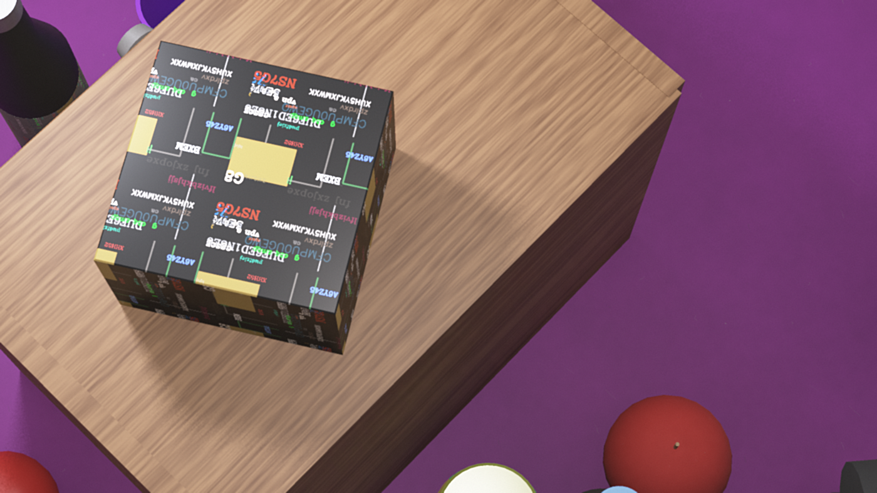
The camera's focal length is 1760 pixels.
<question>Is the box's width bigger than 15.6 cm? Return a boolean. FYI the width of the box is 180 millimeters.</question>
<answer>true</answer>
